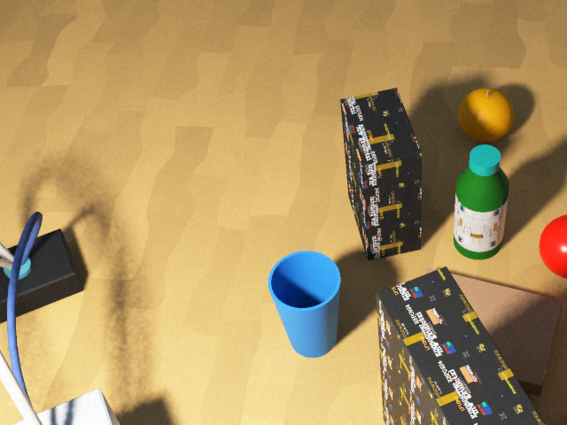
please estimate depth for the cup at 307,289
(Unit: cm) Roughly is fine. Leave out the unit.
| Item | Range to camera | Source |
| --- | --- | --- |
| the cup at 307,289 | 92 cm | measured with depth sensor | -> 92
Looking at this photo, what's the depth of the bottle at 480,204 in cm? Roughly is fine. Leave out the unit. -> 91
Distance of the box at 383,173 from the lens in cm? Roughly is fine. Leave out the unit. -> 89
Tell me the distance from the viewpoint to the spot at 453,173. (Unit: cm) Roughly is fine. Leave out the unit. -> 106
